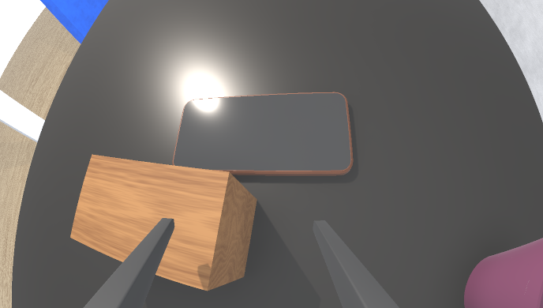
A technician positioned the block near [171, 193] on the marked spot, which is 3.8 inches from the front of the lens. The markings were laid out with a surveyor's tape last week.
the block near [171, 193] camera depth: 3.8 inches
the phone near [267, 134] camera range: 6.1 inches
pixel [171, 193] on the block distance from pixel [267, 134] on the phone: 2.9 inches
